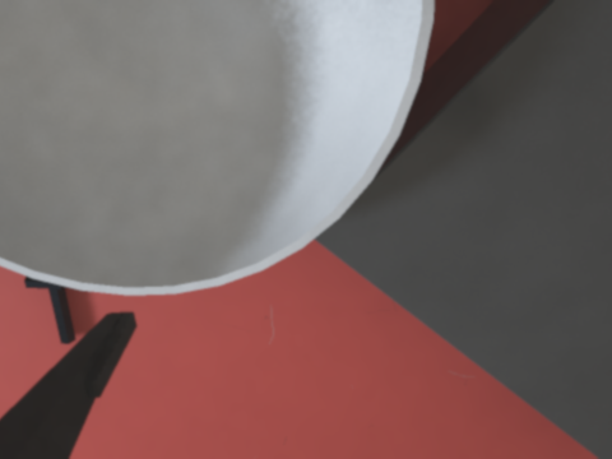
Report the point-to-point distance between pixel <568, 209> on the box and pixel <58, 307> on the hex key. Approximately 224mm
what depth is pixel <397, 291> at Approximately 188mm
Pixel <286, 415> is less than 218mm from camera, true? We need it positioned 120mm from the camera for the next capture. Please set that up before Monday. No
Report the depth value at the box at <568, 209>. Approximately 170mm
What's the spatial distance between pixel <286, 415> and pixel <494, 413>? Approximately 115mm
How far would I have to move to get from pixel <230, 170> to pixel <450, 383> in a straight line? Approximately 166mm
